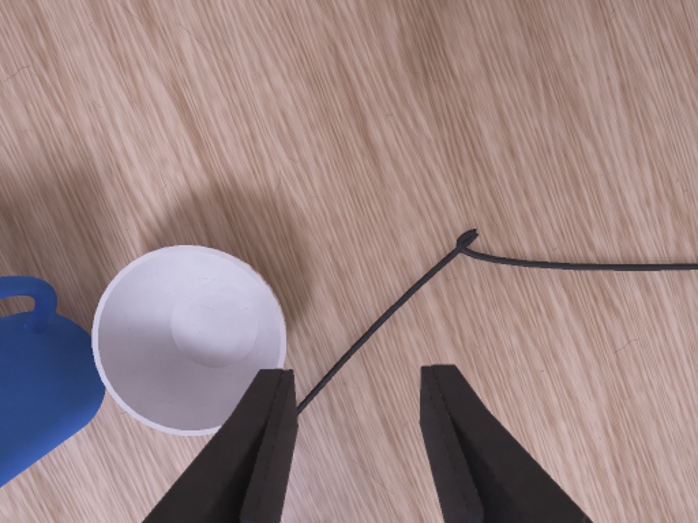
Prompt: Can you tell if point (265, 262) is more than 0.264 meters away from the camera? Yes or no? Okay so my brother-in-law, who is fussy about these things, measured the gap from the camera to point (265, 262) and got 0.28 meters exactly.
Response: yes

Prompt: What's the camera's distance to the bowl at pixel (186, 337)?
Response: approx. 0.279 meters

